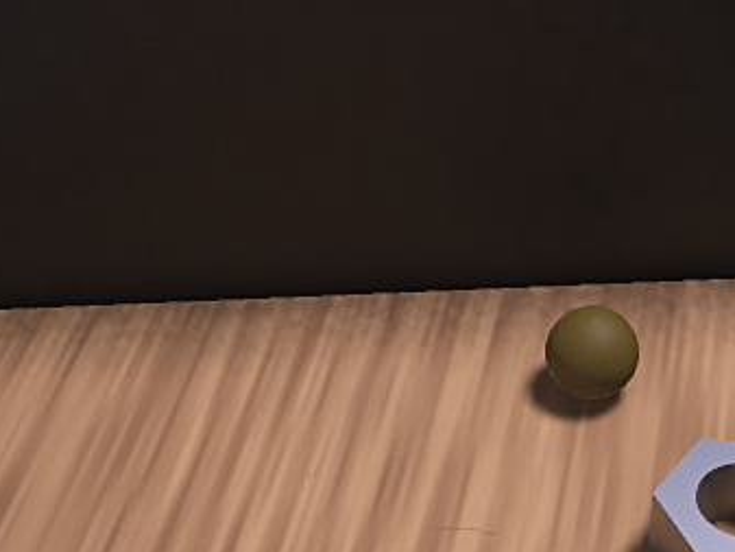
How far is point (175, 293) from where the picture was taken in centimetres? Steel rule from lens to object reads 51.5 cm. 51.5 cm
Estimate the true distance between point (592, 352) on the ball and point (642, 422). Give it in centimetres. about 2.5 cm
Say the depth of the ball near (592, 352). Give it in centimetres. about 46.2 cm
